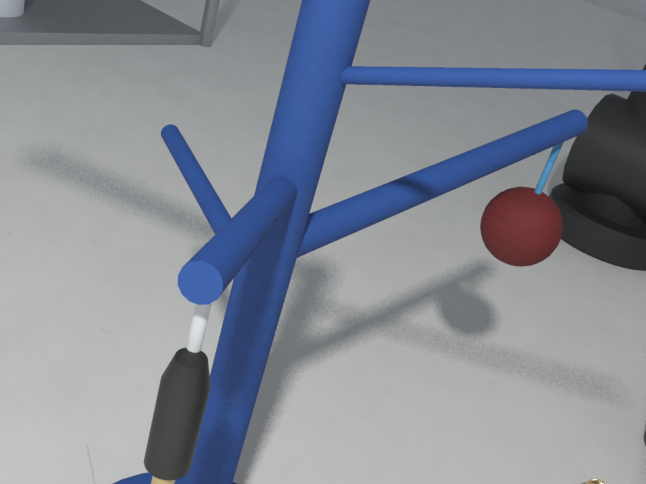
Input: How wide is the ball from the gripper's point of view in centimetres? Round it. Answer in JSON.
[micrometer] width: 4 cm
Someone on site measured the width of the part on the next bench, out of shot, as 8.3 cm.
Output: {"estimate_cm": 4}
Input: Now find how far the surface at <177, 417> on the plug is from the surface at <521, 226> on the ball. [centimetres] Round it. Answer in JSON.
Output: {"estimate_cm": 24}
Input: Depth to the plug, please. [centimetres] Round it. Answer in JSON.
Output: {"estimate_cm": 17}
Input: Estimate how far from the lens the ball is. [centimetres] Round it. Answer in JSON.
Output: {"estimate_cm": 37}
